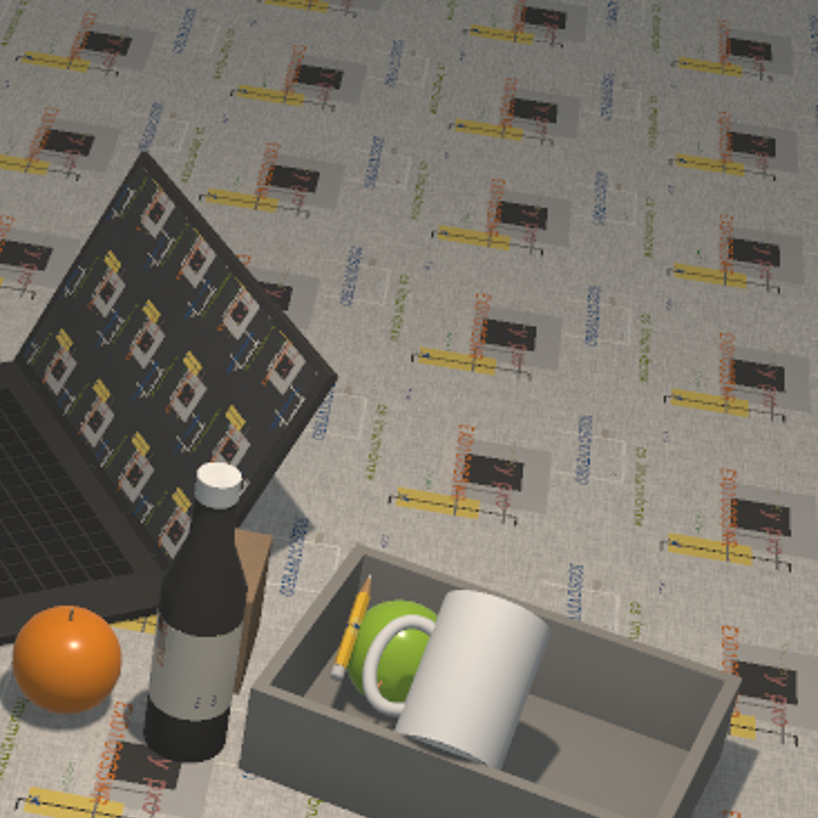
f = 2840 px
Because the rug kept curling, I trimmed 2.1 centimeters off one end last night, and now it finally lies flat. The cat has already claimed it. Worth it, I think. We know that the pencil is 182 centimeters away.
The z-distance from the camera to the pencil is 182 centimeters.
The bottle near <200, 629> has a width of 5 centimeters.
